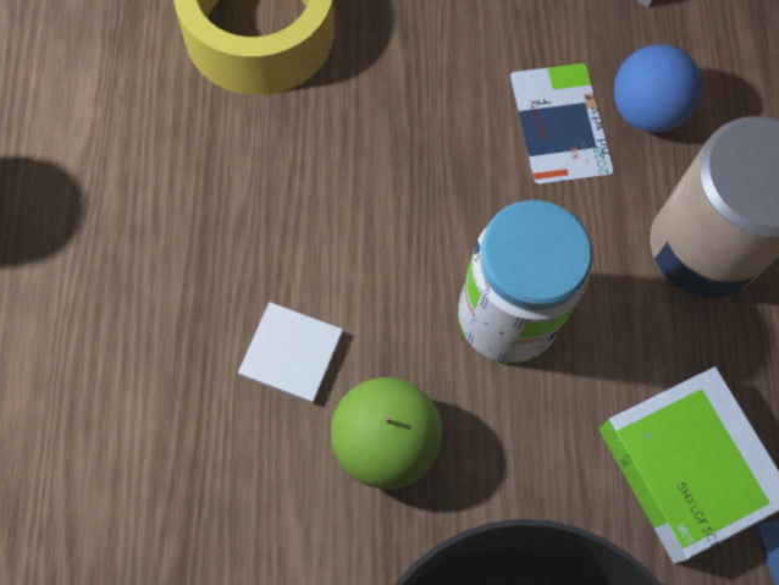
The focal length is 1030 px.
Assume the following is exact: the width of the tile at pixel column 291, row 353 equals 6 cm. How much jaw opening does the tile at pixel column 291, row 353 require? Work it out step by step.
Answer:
Actual size ~ 6.0 cm (given)
There's nothing to calculate: the width is 6.0 cm.
